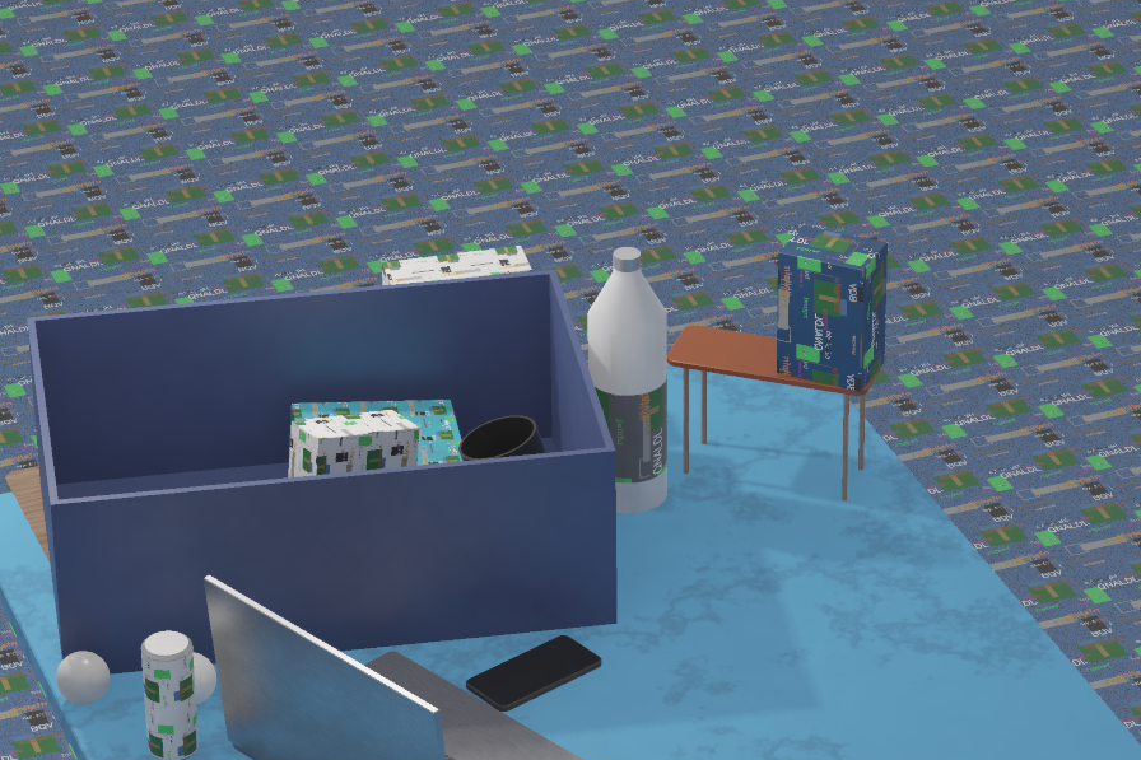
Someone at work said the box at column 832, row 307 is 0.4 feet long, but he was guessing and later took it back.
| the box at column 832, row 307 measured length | 0.6 feet |
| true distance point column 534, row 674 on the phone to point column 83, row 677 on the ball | 1.6 feet |
